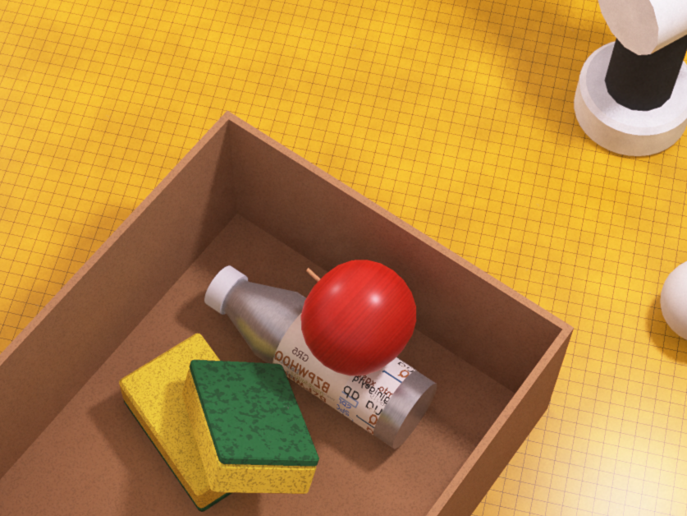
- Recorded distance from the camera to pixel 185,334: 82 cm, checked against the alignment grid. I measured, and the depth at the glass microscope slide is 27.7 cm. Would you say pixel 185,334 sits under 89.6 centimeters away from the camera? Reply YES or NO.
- YES.
